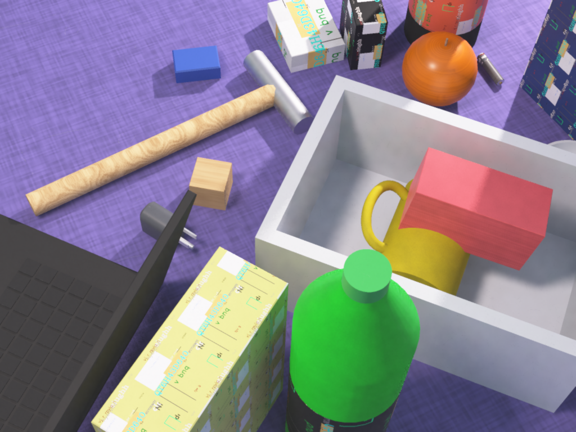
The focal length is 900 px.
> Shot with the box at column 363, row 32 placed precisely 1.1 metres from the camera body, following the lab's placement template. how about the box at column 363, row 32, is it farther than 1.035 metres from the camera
yes
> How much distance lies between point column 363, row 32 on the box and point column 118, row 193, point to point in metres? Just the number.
0.354
